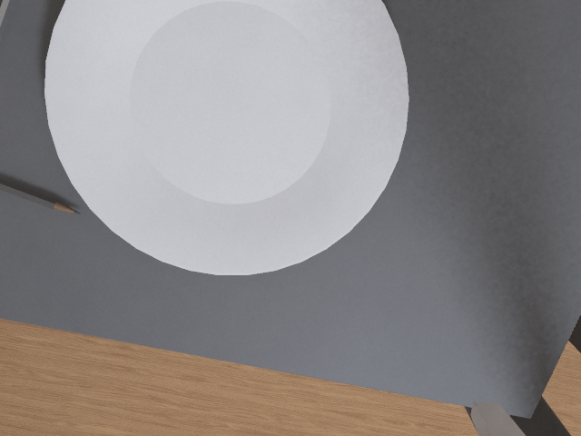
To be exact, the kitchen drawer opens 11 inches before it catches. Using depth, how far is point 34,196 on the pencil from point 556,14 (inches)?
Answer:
16 inches
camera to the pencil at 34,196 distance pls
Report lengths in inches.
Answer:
16 inches
